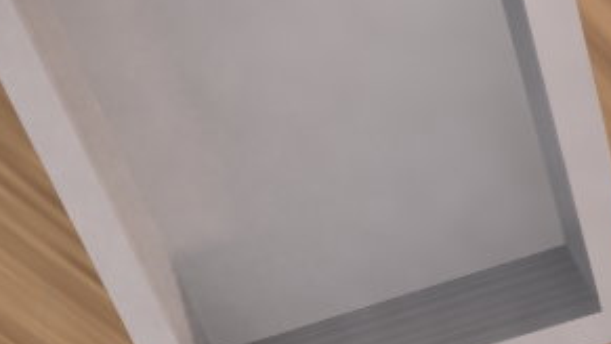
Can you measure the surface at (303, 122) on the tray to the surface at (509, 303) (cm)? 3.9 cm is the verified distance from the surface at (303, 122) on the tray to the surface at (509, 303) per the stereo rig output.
3.9 cm
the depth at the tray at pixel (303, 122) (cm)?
16.4 cm
